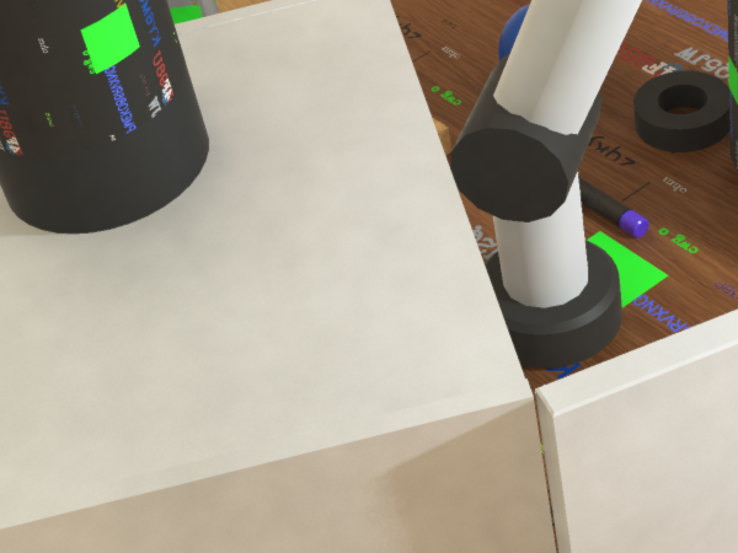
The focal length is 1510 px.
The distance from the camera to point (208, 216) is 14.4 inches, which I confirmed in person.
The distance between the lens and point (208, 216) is 14.4 inches.
